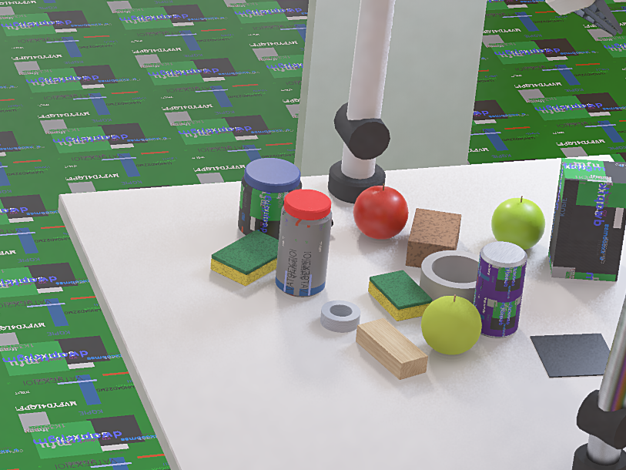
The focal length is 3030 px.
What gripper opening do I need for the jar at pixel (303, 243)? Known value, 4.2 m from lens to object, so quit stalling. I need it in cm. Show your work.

Distance from the camera = 420.0 cm, as given
Edges: (279, 240), (329, 245)
Apparent size = √((329 − 279)² + (245 − 240)²) = 50 px
Physical size = distance from the camera × apparent size ÷ focal length = 420.0 × 50 ÷ 3030 = 6.9 cm
